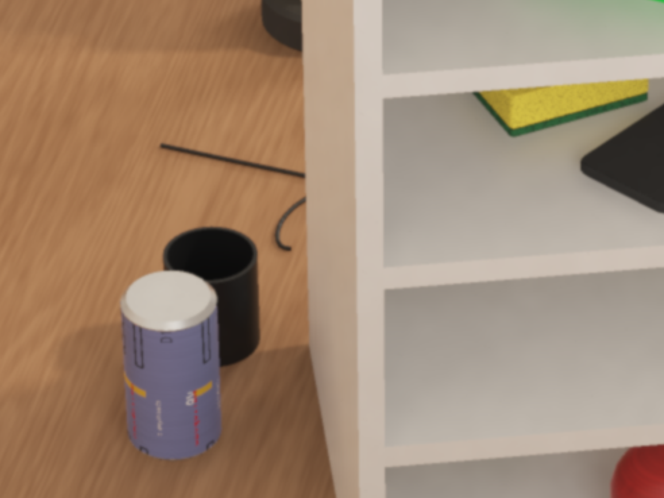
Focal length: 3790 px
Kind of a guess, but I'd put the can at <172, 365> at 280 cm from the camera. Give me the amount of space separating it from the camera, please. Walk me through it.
Real span ≈ 13.3 cm
Edge pixels: (167, 271), (175, 459)
Span in pixels = √((175 - 167)² + (459 - 271)²) = 188 px
Distance from the camera = focal length × real span / span in pixels = 3790 × 13.3 / 188 = 268.1 cm
